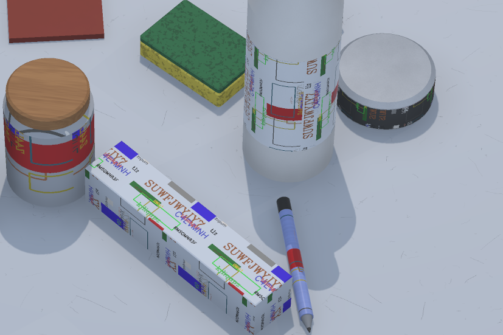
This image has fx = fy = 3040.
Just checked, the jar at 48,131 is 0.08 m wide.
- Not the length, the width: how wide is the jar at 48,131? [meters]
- 0.08 m
